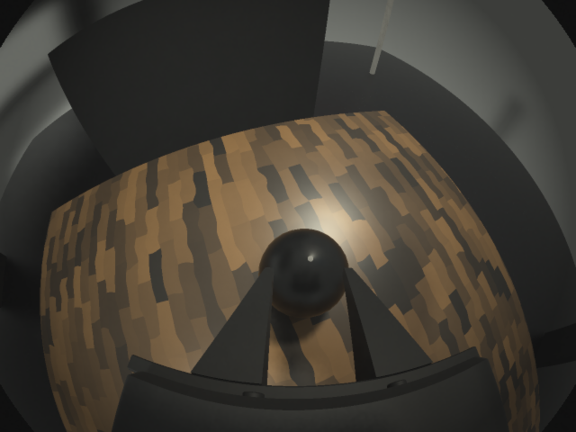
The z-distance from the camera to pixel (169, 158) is 252 mm.
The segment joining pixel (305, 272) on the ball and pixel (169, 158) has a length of 249 mm.
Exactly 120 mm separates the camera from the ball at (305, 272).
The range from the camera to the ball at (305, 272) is 120 mm.
